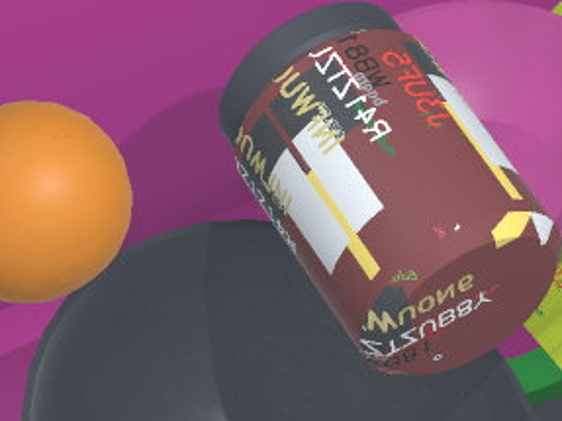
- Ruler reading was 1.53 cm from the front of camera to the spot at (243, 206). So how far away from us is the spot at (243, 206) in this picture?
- About 1.53 metres, going by the photo. Is 1.53 cm a typo?
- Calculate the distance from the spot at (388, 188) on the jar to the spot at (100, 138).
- Approximately 0.11 metres
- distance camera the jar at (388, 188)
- Approximately 1.26 metres
